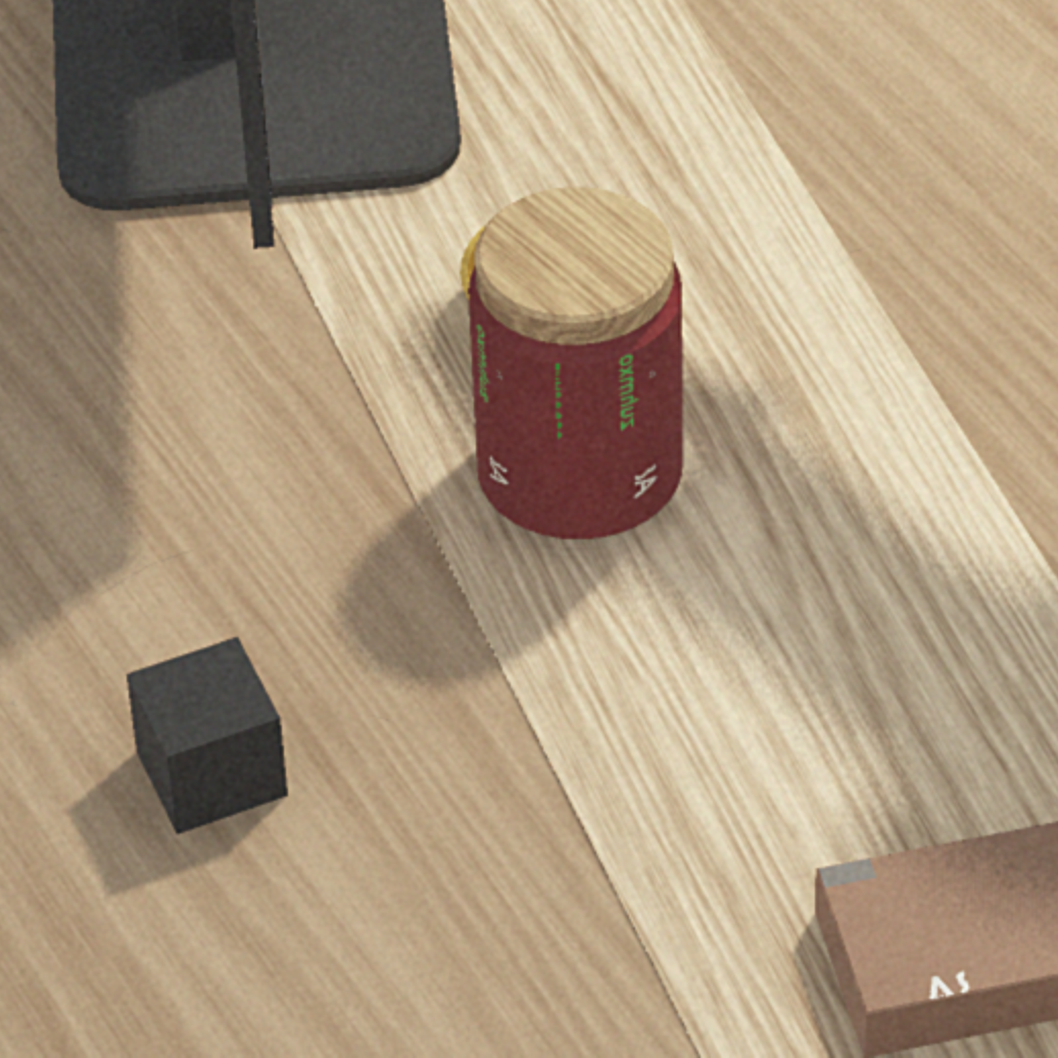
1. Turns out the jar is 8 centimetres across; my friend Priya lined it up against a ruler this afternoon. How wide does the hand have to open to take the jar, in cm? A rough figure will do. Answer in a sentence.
You said it's 8 centimetres.
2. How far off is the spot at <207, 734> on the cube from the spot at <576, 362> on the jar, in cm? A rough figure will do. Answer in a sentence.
It comes to 20 centimetres.
